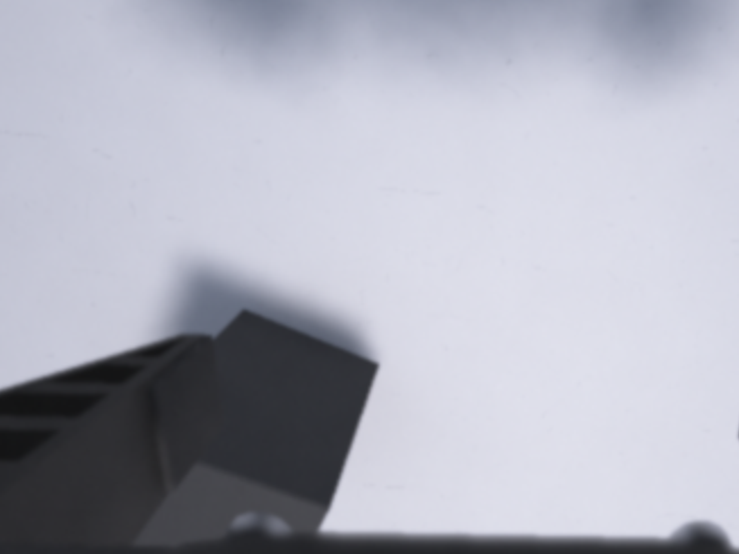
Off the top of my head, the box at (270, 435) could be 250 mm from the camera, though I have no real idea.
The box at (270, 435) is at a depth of 199 mm.
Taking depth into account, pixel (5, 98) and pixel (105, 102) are 37 mm apart.
